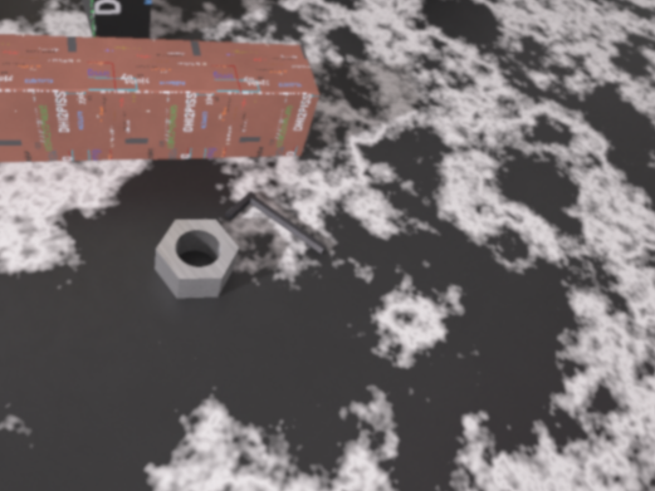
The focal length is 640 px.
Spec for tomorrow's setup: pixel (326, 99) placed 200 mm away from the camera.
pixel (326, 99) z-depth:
396 mm
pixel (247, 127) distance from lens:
333 mm
